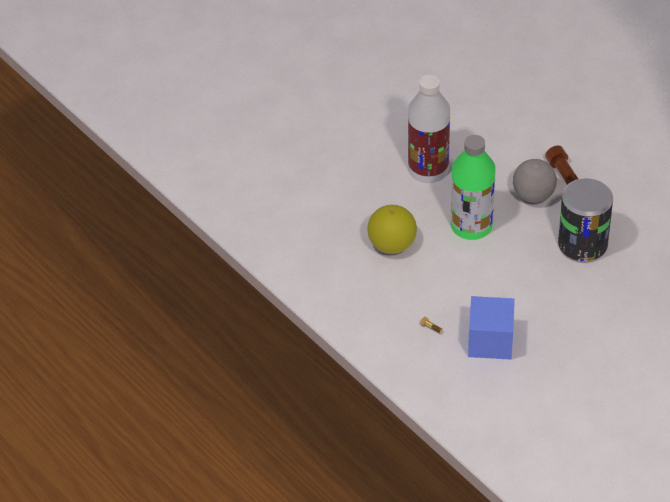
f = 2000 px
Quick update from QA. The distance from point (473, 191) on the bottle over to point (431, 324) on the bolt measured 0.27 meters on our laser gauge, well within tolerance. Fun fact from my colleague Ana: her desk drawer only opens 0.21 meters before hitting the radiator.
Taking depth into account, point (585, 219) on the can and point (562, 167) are 0.25 meters apart.
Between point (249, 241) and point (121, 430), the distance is 0.92 meters.
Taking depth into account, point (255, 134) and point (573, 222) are 0.72 meters apart.
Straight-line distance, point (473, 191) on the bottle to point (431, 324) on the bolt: 0.27 meters.
